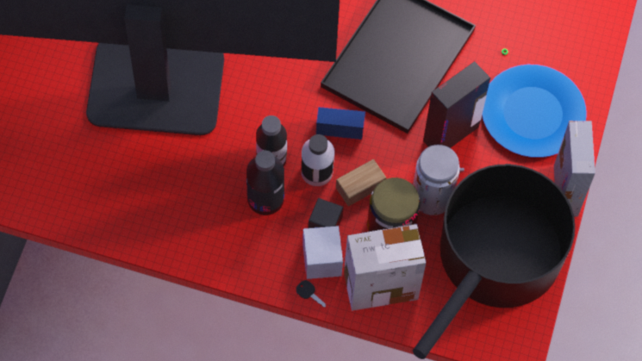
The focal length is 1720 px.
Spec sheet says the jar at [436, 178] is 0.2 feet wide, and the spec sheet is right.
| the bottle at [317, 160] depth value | 8.4 feet |
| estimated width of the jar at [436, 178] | 0.2 feet |
